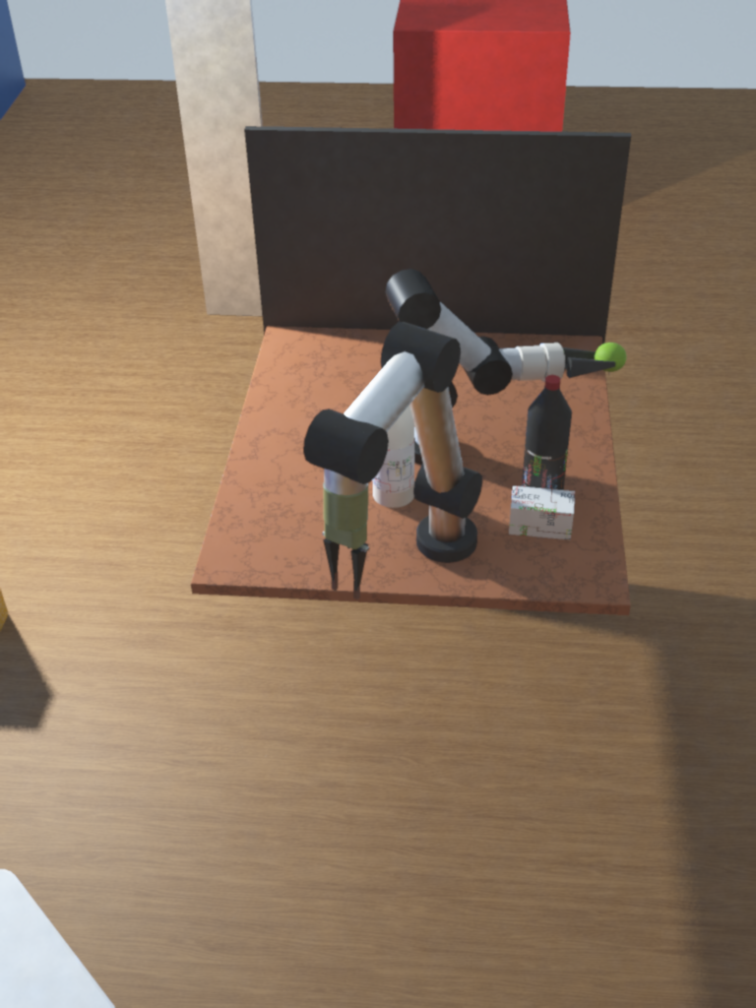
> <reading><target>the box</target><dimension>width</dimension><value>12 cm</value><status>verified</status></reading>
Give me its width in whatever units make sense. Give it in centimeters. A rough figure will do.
12 cm
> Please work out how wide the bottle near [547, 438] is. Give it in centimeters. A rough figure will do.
About 8 cm
